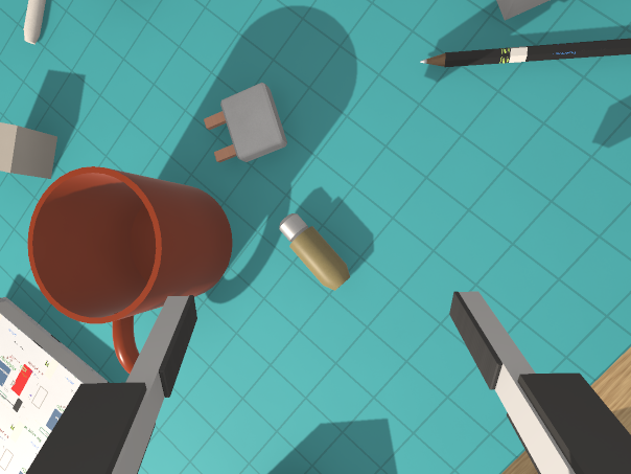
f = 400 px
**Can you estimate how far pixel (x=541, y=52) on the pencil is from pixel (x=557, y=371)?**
17 centimeters

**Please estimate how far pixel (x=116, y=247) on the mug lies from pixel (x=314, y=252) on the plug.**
13.1 centimeters

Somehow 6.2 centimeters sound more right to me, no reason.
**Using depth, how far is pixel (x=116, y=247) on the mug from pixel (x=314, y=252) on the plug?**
13.1 centimeters

